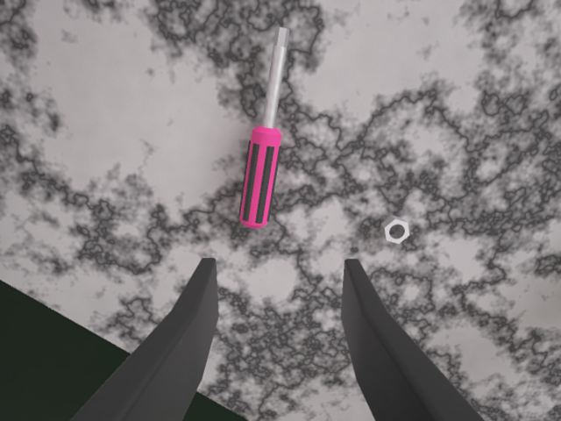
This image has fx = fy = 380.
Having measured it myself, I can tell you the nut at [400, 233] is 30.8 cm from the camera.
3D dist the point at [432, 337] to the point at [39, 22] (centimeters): 39.4
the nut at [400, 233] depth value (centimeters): 30.8
